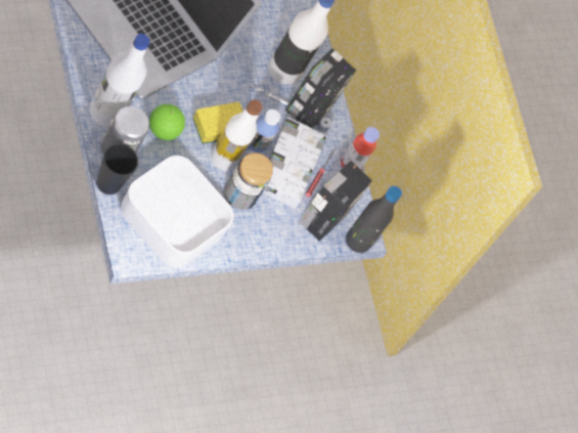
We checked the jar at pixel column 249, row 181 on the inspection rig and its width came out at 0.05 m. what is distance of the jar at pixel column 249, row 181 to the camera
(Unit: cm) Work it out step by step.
Real size ≈ 5.0 cm, as given
Edge pixels: (234, 172), (263, 191)
Apparent size = sqrt((263 - 234)^2 + (191 - 172)^2) = 35 px
Focal length ≈ 2390 px
Depth = focal length * real size / apparent size = 2390 * 5.0 / 35 = 341.4 cm
